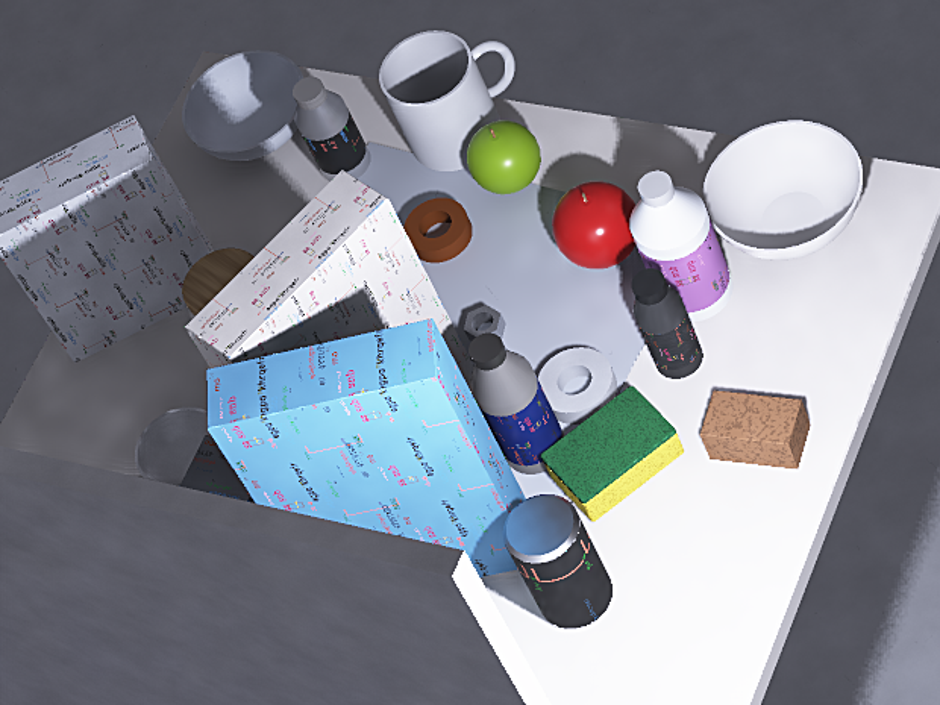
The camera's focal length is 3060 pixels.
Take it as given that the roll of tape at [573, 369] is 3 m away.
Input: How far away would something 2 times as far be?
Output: 6 m
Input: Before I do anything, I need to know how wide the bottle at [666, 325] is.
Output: around 0.05 m
